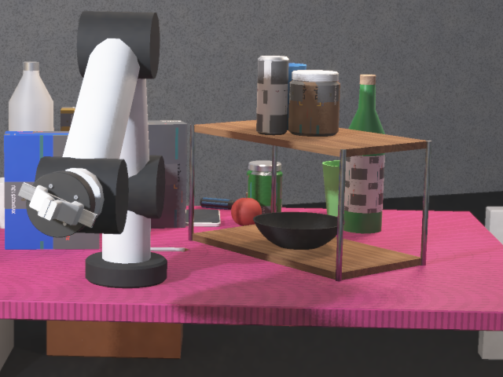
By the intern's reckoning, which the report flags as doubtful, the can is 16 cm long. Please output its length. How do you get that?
Distance ≈ 222.6 cm
Edges: (271, 134), (273, 56)
Size in the image = √((273 - 271)² + (134 - 56)²) = 78 px
Focal length ≈ 1300 px
True size = distance · size in the image / focal length = 222.6 · 78 / 1300 = 13.4 cm
